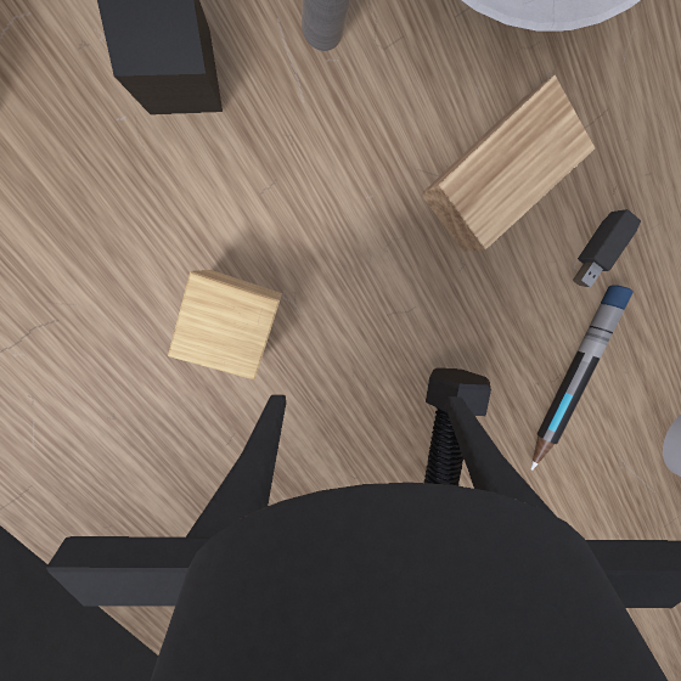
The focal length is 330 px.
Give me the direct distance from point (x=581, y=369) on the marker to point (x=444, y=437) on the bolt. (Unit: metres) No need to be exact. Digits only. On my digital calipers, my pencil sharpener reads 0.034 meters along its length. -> 0.1
